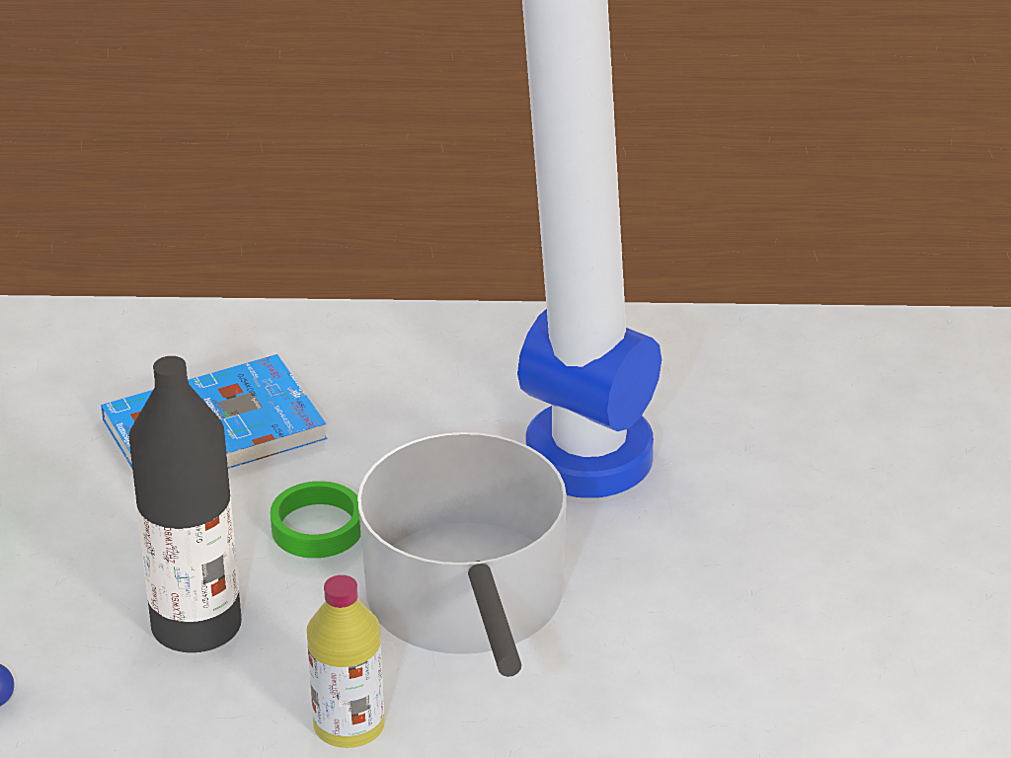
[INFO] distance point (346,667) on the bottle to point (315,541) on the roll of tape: 0.28 m
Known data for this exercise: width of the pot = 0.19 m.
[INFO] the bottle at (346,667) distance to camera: 2.57 m
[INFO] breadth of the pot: 0.19 m
